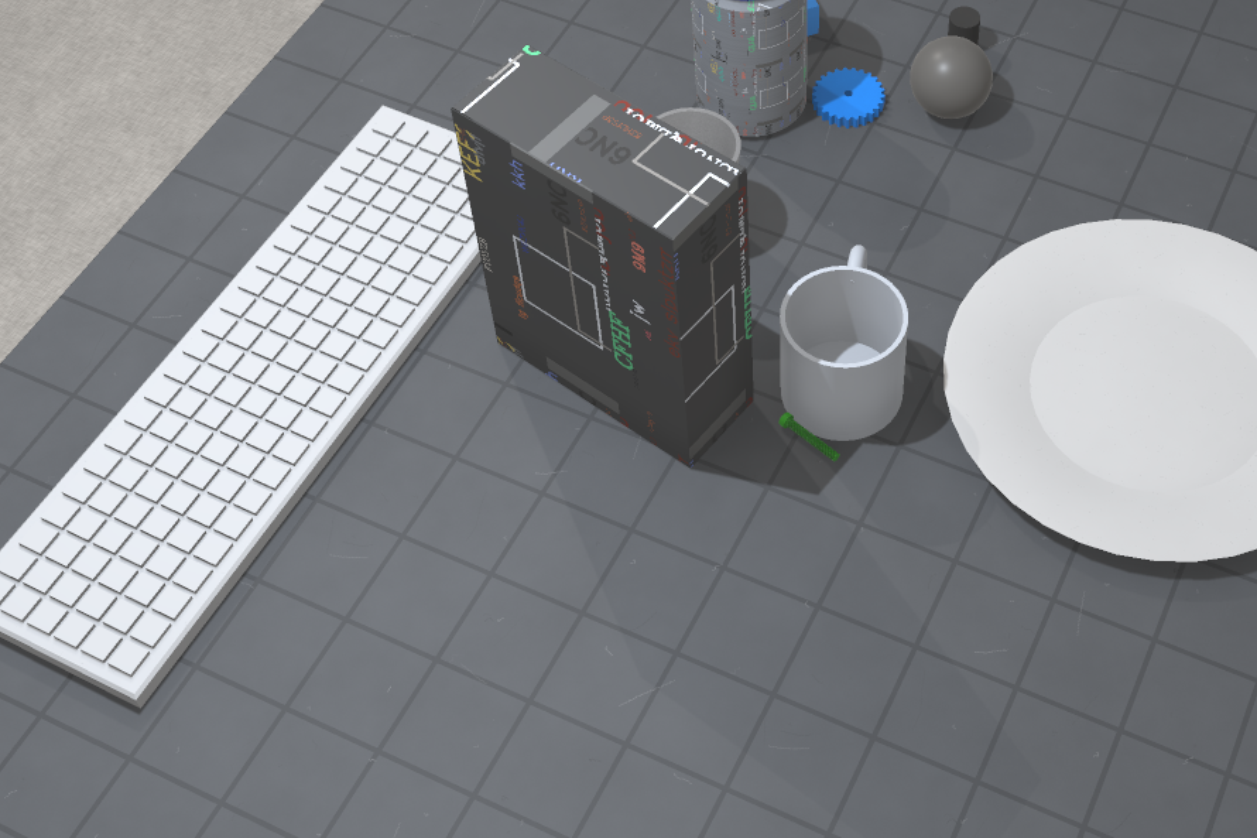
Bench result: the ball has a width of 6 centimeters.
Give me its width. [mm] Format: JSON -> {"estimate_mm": 60}
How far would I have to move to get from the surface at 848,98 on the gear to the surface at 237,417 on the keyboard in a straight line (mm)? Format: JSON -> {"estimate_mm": 510}
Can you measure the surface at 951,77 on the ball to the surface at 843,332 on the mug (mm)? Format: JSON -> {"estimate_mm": 226}
